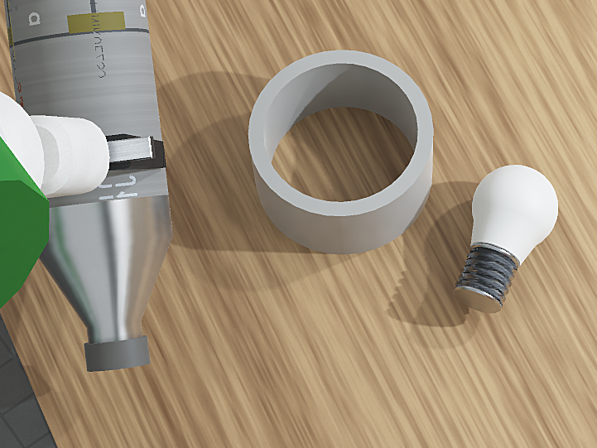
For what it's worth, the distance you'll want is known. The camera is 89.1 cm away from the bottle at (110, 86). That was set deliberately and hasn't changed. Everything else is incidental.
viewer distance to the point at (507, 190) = 94.5 cm
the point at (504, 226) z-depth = 94.3 cm
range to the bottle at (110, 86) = 89.1 cm
